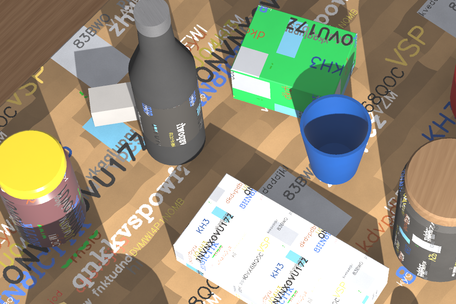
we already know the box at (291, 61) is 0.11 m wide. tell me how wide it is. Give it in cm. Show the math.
Physical size = 11.0 cm (from the question)
No estimate is needed, so the answer is 11.0 cm.
